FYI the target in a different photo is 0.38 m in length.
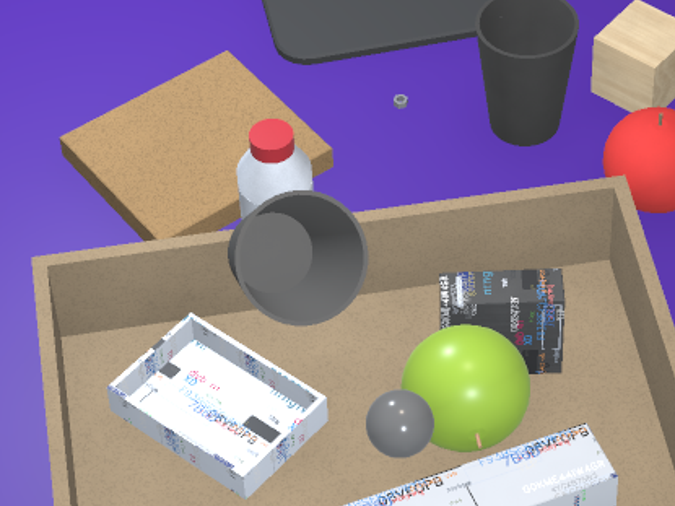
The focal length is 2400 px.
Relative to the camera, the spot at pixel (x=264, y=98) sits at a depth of 1.76 m.
